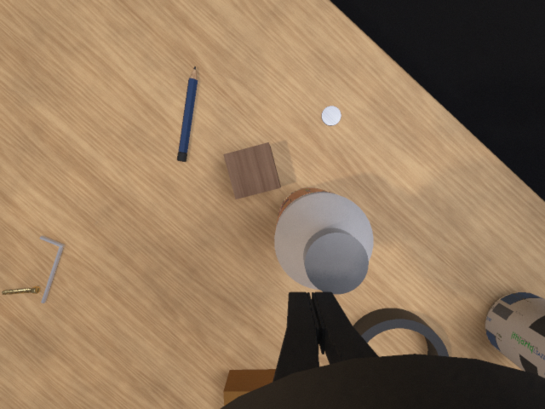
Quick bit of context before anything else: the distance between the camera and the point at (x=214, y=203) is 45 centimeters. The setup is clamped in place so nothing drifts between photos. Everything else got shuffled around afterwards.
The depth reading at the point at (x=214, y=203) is 45 centimeters.
